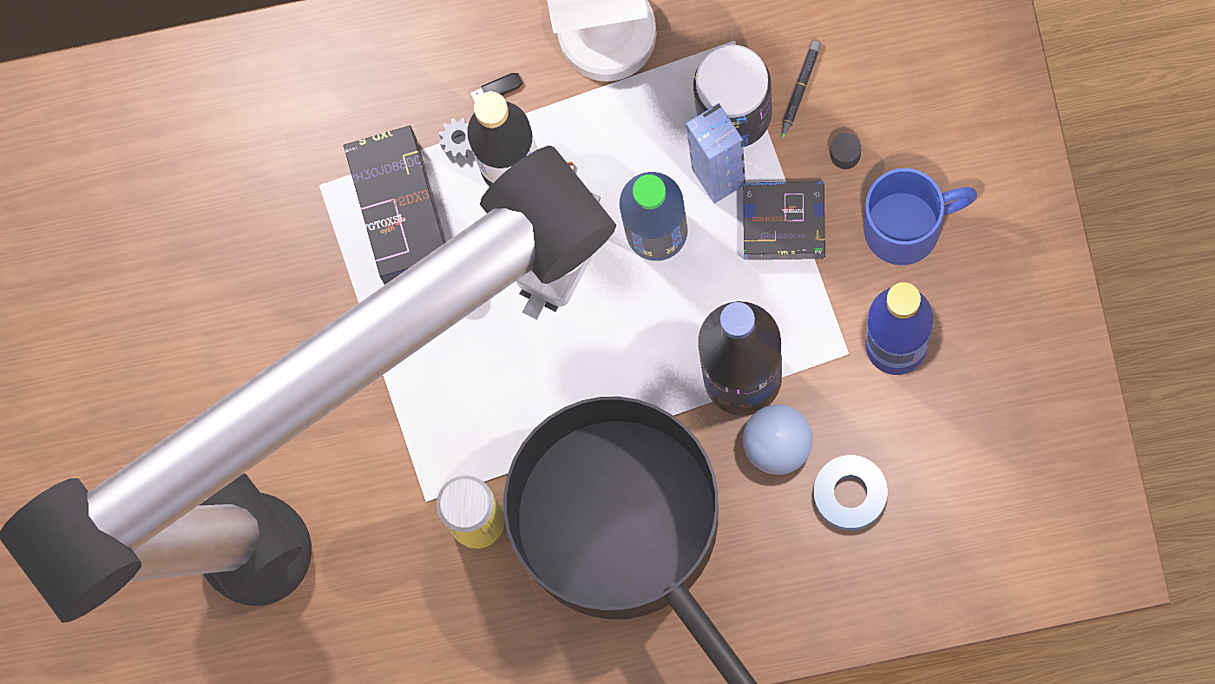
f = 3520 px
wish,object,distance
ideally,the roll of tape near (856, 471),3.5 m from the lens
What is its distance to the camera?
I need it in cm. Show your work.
Actual size ≈ 6.8 cm
Endpoints: (814, 492), (886, 492)
Size in pixels = 886 - 814 = 72 px
Depth = focal length * actual size / size in pixels = 3520 * 6.8 / 72 = 332.4 cm
